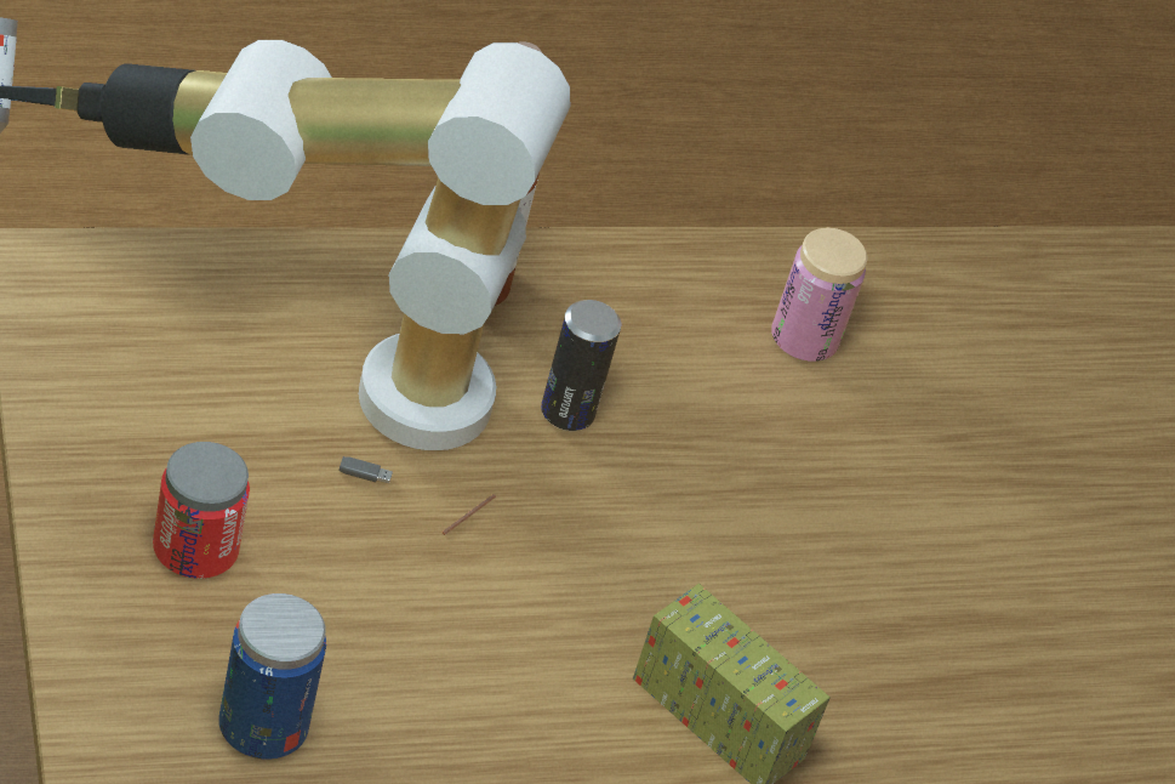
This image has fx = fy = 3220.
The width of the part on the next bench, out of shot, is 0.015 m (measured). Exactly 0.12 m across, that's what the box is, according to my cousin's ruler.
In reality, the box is 0.12 m wide.
